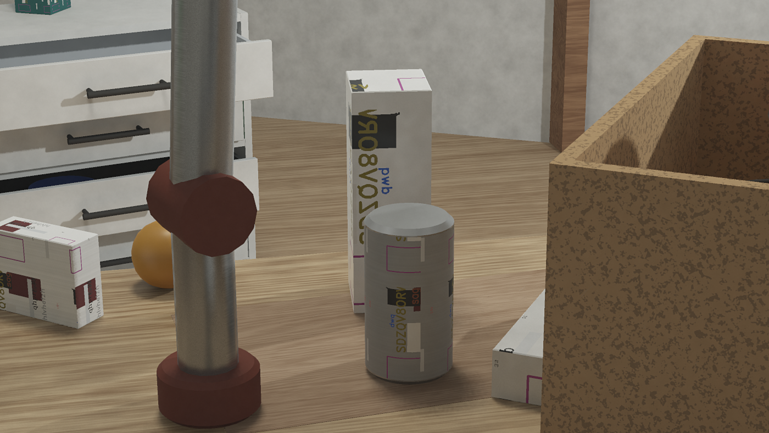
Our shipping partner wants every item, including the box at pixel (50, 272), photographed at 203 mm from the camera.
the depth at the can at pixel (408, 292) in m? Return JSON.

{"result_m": 1.088}

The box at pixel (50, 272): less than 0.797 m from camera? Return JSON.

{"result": false}

